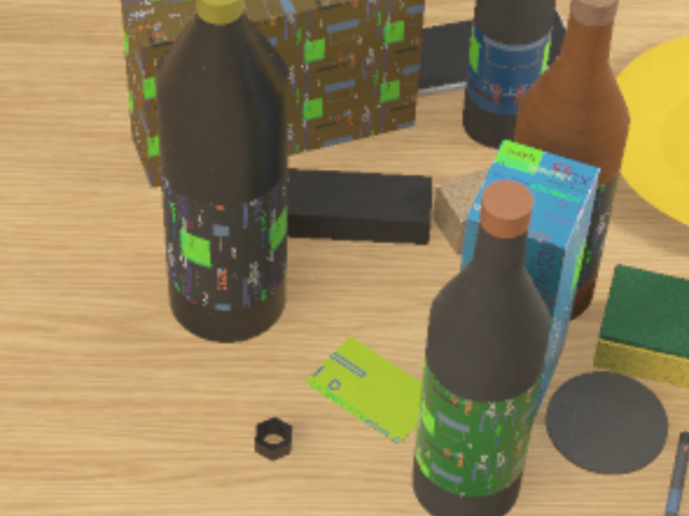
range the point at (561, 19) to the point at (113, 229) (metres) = 0.43
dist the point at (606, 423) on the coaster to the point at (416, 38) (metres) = 0.33
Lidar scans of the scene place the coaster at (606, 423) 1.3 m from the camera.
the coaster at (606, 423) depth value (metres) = 1.3
